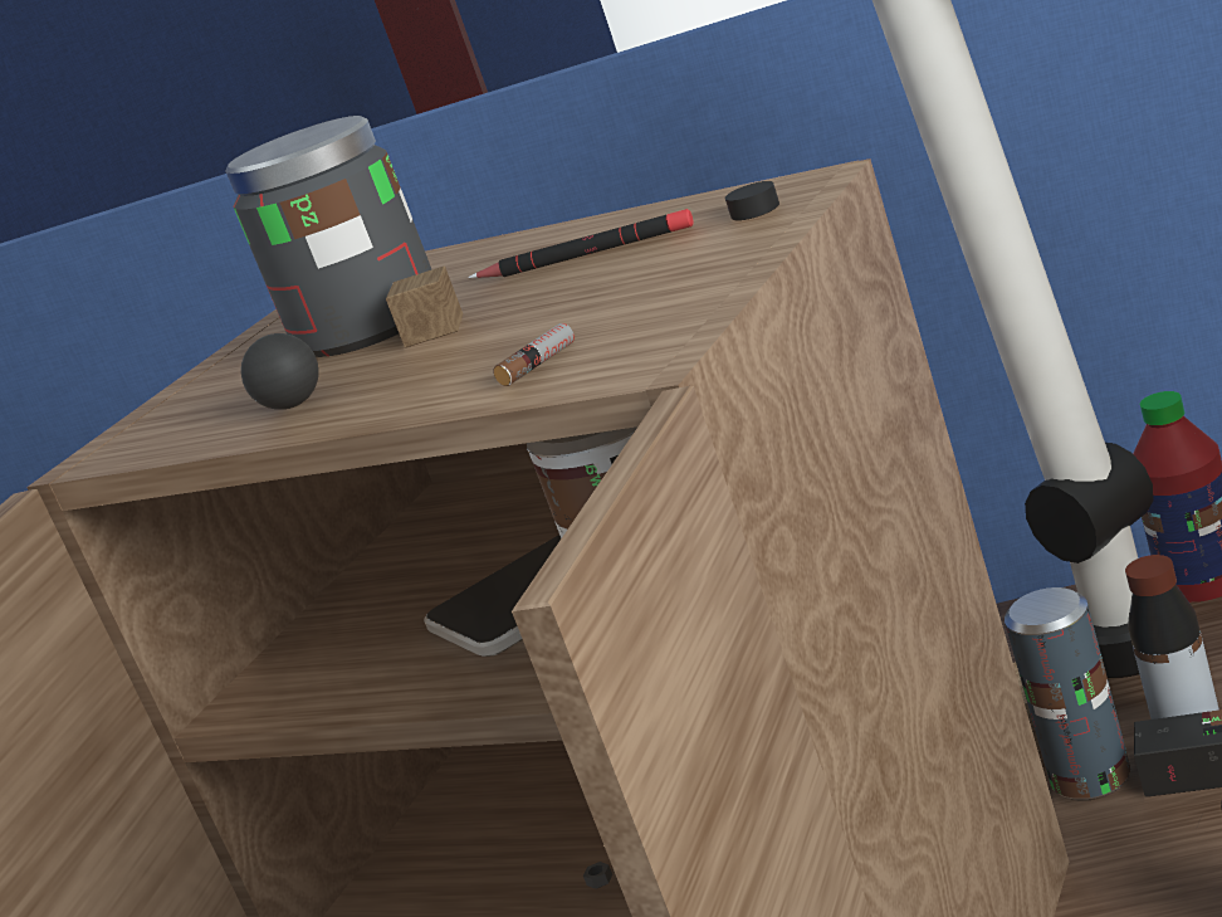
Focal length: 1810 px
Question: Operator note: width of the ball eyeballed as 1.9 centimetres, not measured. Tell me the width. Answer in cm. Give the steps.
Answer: Distance from the camera ≈ 84.8 cm
Edges: (252, 344), (306, 398)
Size in the image = √((306 − 252)² + (398 − 344)²) = 76 px
Real size = distance from the camera × size in the image / focal length = 84.8 × 76 / 1810 = 3.6 cm
